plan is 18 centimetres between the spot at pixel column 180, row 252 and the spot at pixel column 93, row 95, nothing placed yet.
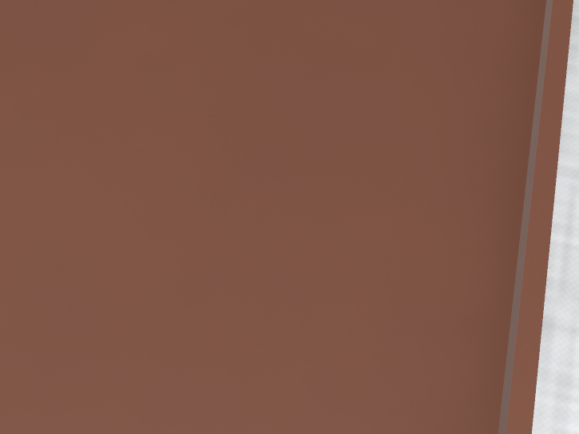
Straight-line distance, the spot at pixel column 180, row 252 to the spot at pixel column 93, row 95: 6.5 centimetres.
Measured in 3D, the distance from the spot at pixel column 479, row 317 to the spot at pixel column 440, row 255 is 2.3 centimetres.
